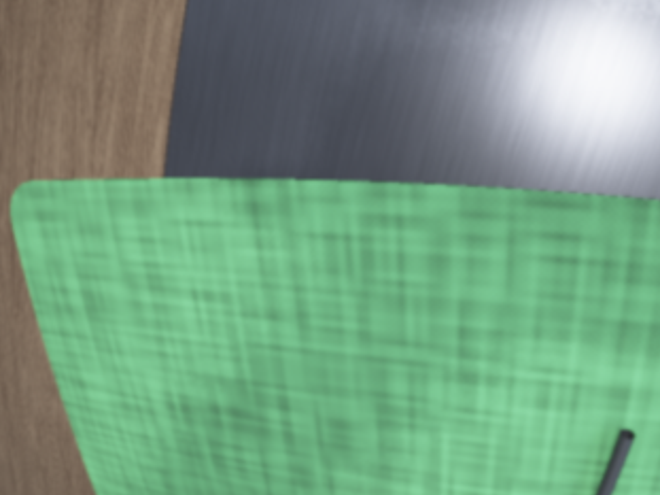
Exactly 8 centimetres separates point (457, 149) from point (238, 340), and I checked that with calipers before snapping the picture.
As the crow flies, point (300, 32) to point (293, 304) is 7 centimetres.
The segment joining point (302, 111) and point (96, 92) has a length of 109 centimetres.
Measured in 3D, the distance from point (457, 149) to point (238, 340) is 8 centimetres.
